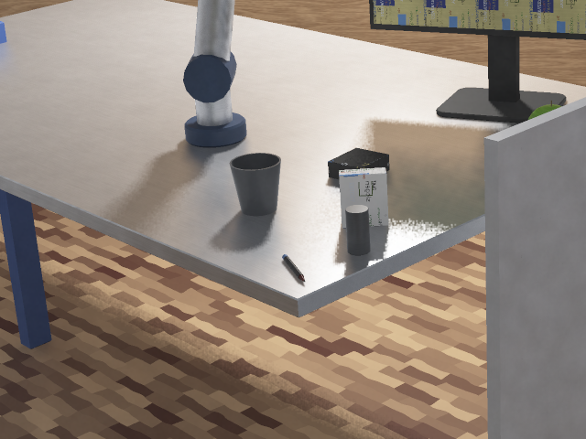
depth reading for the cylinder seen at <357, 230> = 2 metres
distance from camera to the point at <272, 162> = 2.2 metres
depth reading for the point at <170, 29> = 3.3 metres
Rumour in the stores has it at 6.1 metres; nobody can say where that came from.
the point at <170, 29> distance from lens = 3.3 metres
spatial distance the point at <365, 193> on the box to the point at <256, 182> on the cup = 0.2 metres
